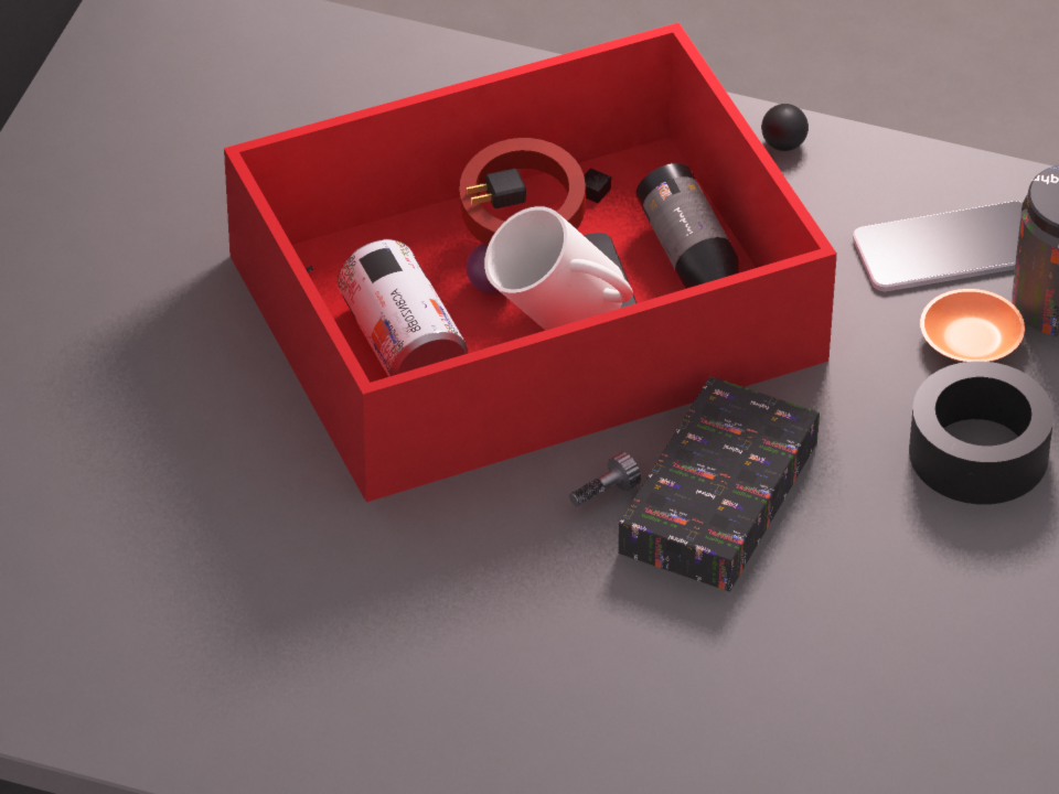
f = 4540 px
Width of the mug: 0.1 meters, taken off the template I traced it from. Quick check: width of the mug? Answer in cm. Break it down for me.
Physical span: about 10.0 cm (from the question)
Answer: 10.0 cm
